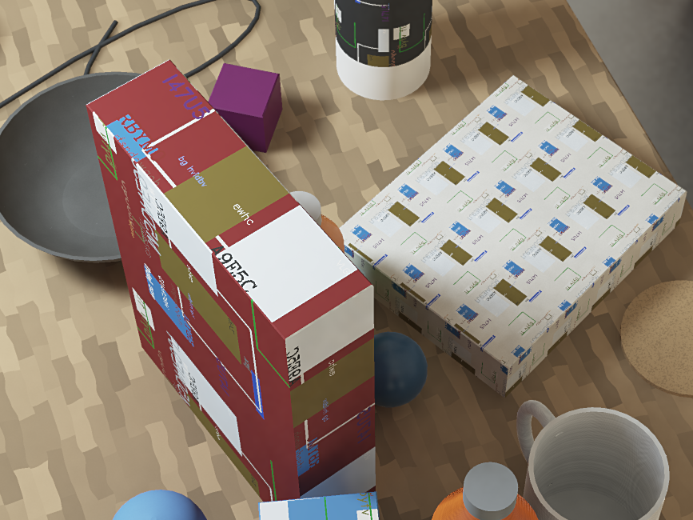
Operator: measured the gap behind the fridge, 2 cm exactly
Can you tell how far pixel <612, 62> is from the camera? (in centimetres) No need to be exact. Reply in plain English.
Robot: Around 258 cm.
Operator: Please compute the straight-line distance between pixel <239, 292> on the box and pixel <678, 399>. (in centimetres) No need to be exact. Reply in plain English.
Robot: Around 40 cm.
